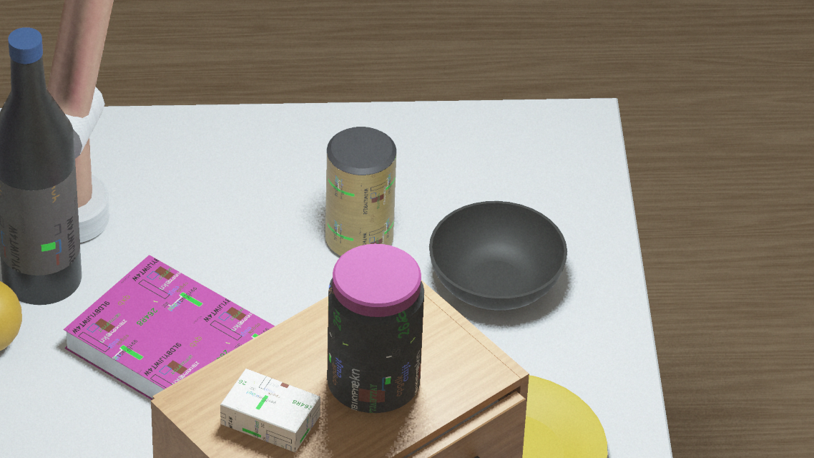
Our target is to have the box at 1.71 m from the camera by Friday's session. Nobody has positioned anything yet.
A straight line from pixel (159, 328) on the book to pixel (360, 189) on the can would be 0.23 m long.
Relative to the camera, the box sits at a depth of 2.51 m.
